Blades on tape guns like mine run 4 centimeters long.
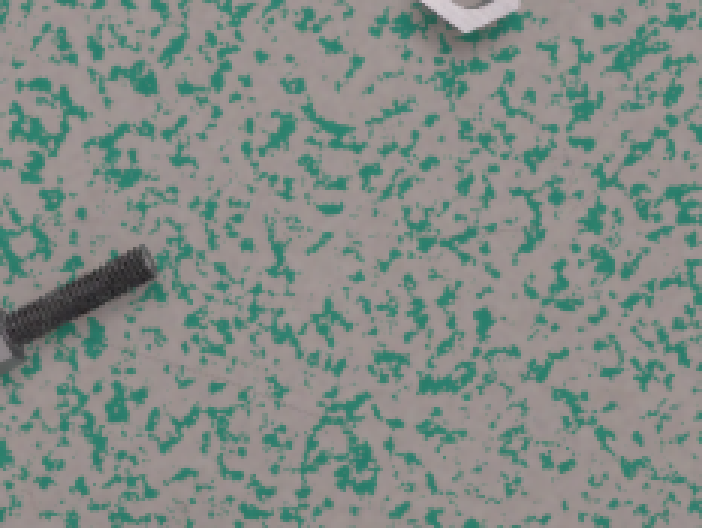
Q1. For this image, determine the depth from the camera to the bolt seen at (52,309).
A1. 27.9 centimeters

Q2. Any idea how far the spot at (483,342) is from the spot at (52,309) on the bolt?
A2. 9.1 centimeters

